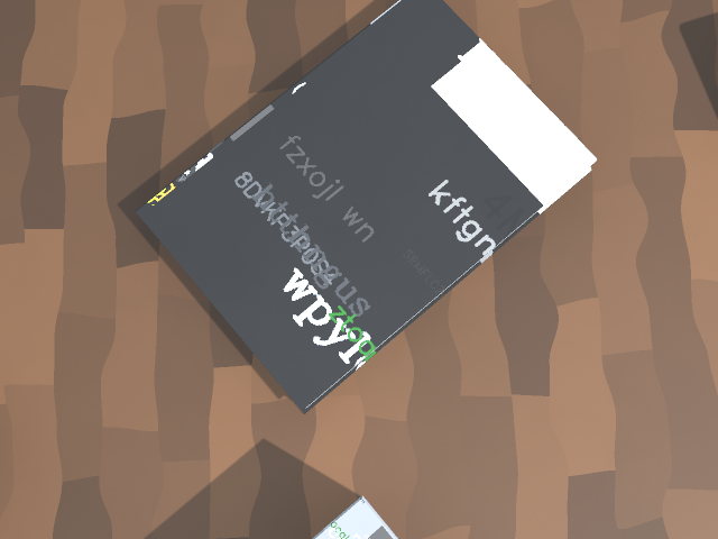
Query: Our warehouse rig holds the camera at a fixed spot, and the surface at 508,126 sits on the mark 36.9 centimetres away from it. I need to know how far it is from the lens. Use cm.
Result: 36.9
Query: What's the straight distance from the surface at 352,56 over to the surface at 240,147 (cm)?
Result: 5.2
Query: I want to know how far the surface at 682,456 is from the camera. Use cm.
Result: 35
